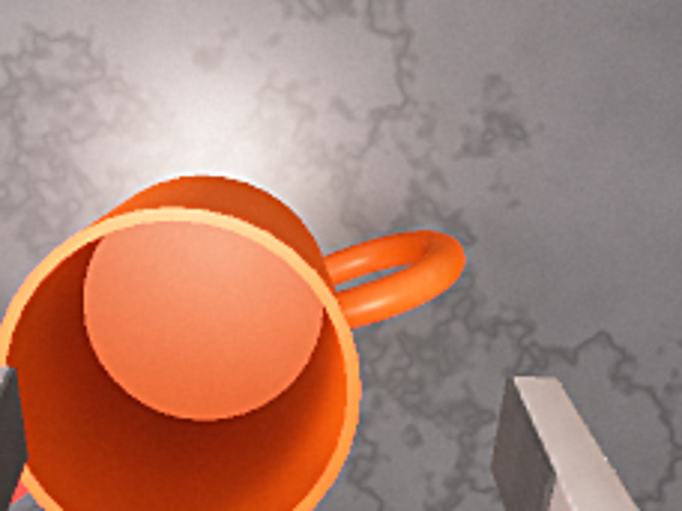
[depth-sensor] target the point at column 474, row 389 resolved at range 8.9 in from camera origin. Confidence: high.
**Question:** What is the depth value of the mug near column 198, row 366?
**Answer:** roughly 8.4 in

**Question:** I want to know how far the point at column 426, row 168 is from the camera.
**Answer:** roughly 8.4 in

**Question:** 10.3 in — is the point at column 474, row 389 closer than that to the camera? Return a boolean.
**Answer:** true

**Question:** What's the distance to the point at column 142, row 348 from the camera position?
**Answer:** roughly 8.3 in

